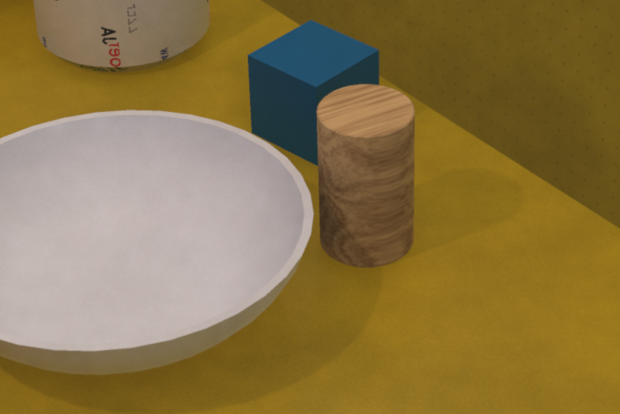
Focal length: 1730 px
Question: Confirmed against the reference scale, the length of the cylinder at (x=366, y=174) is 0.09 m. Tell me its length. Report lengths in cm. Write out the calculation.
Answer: Physical size = 9.0 cm (your figure)
No estimate is needed, so the answer is 9.0 cm.
